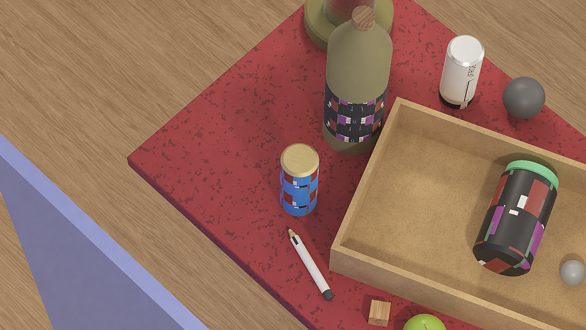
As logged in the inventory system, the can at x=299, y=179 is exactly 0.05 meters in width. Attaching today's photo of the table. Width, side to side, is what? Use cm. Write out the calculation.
Physical span = 5.0 cm, as given
So the width is 5.0 cm.
